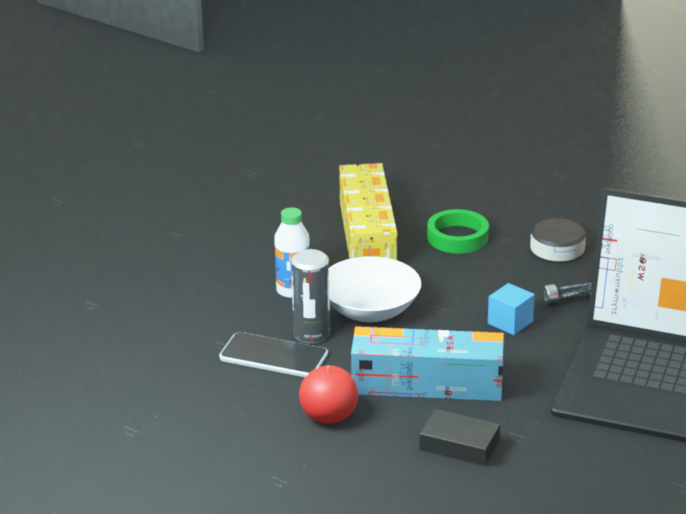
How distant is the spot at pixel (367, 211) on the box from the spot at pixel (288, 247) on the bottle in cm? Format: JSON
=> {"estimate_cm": 18}
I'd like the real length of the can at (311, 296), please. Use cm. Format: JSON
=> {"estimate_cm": 14}
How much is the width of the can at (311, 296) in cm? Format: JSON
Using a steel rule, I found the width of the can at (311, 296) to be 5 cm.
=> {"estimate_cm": 5}
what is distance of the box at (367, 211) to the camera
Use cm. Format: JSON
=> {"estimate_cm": 271}
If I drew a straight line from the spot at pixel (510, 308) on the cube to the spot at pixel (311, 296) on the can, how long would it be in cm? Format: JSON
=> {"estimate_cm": 28}
